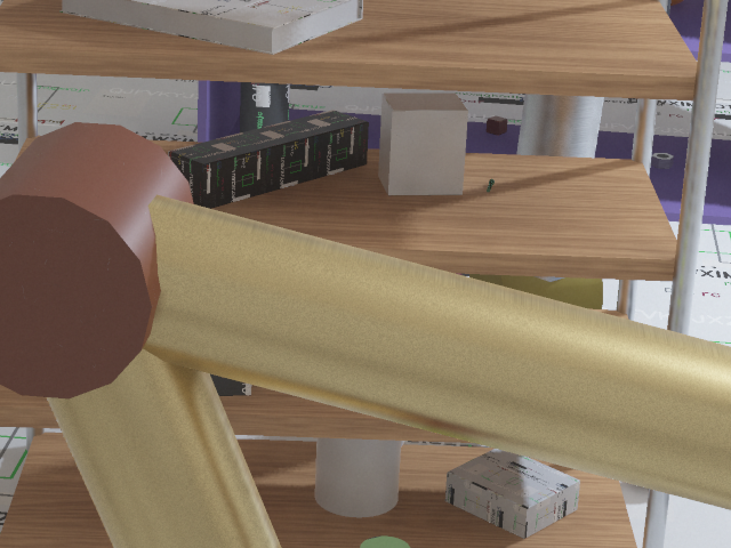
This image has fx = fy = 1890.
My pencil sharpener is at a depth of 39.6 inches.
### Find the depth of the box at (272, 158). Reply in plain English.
Approximately 58.3 inches.

